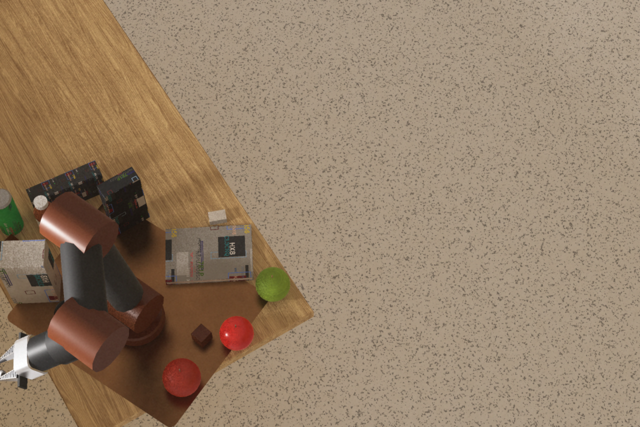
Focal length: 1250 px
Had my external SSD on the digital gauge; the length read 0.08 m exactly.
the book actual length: 0.19 m
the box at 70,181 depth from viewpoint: 2.82 m
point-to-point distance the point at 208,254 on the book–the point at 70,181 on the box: 0.35 m
